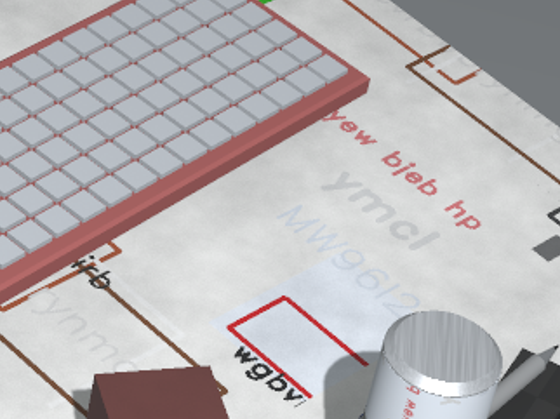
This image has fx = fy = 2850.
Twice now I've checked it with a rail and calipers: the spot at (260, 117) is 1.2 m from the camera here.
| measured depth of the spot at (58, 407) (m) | 1.1 |
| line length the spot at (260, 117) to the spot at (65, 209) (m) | 0.1 |
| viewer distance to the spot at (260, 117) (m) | 1.2 |
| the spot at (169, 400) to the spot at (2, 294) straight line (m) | 0.1 |
